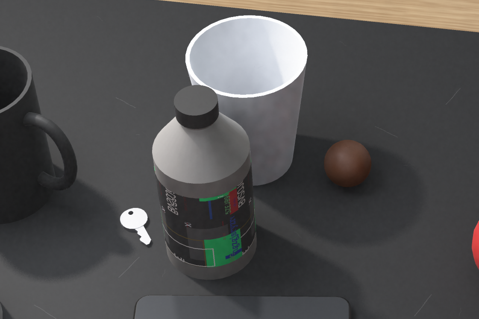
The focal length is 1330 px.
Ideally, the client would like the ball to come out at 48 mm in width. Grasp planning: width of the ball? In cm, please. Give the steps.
Distance from the camera ≈ 103.7 cm
Edges: (324, 163), (371, 163)
Span in the image = 371 - 324 = 47 px
True span = distance from the camera * span in the image / focal length = 103.7 * 47 / 1330 = 3.7 cm
